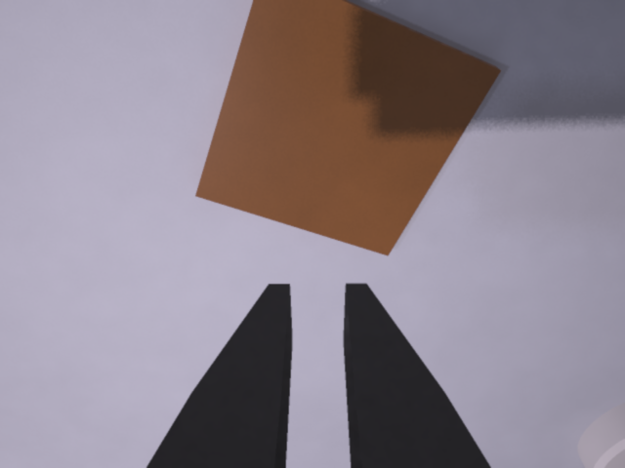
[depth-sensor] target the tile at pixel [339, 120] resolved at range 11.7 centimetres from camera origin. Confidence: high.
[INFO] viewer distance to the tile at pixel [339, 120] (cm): 11.7
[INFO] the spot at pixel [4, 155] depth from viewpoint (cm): 12.4
